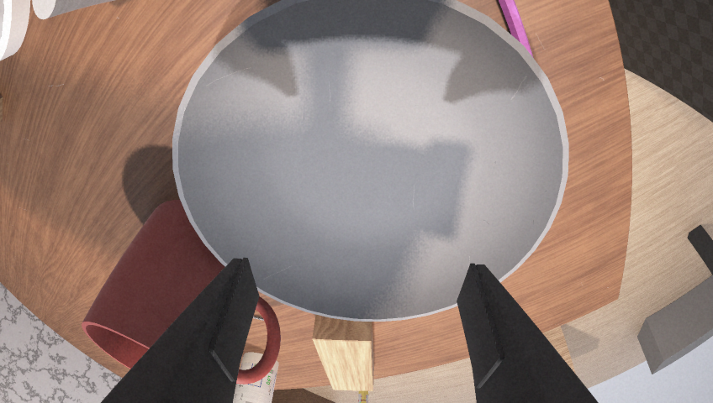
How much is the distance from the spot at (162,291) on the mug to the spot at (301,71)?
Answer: 129 millimetres
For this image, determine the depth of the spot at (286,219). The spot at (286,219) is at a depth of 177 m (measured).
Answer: I think there's been a mix-up: it looks like 177 millimetres, not 177 m.
